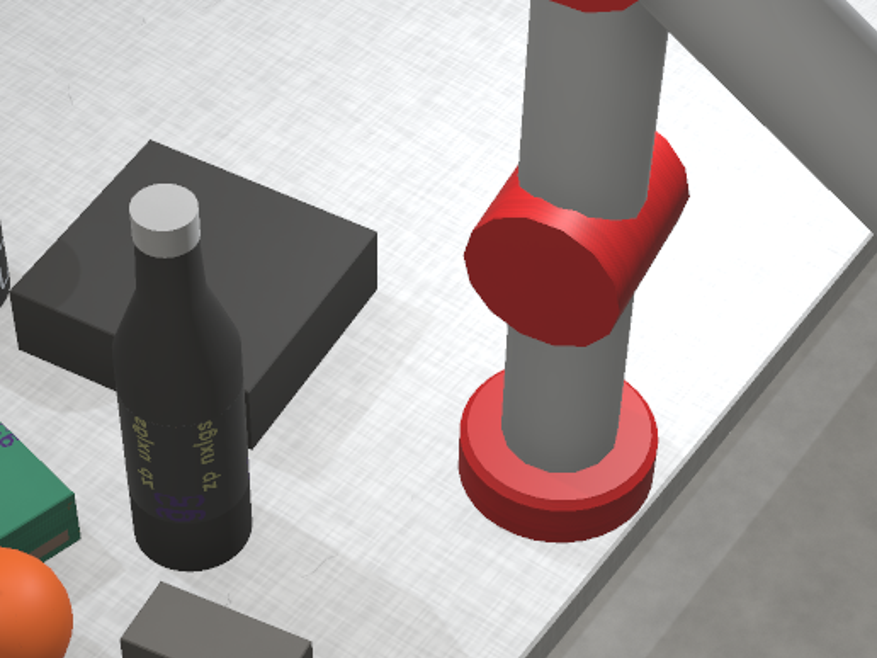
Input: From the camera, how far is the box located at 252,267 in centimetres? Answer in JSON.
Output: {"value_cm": 129.2}
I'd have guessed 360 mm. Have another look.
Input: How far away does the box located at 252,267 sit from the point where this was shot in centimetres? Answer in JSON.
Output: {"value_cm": 129.2}
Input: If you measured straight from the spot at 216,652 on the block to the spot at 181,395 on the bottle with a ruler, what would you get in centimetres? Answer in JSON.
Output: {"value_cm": 13.4}
